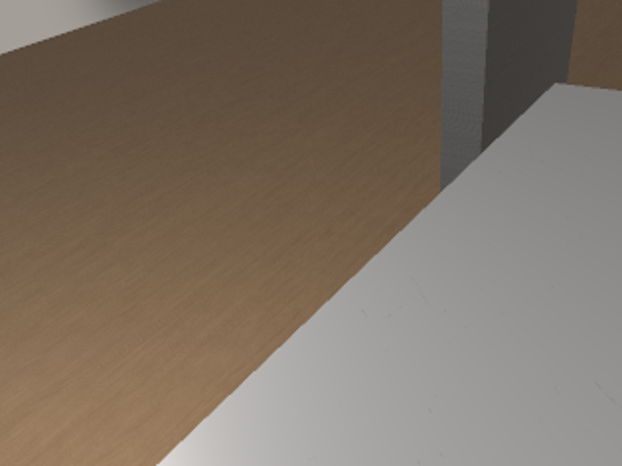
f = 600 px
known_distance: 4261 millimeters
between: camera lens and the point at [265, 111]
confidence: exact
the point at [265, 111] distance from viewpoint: 4261 millimeters
